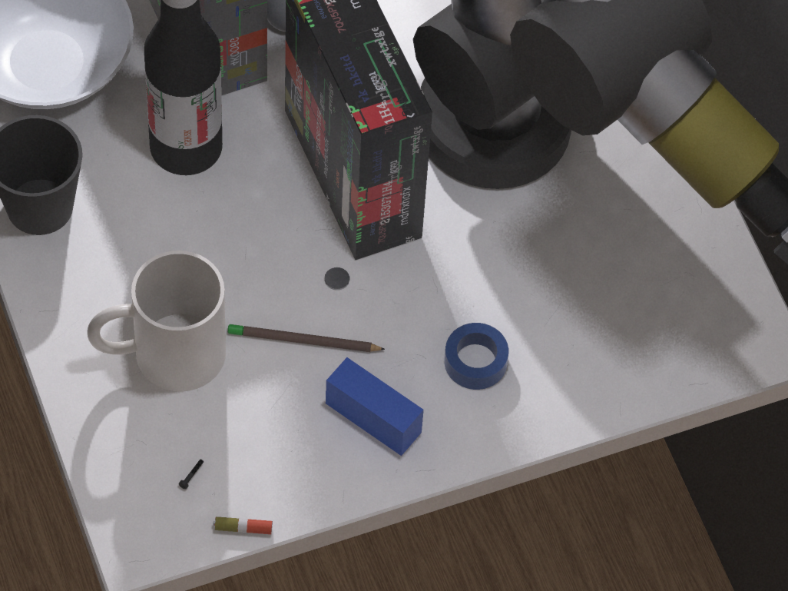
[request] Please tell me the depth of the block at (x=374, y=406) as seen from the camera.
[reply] 2.42 m
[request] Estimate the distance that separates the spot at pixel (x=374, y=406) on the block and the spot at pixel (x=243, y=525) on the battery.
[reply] 0.14 m
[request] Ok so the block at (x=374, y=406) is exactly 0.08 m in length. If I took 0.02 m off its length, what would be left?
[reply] 0.06 m
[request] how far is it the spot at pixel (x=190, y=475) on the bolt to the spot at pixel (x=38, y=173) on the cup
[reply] 0.29 m
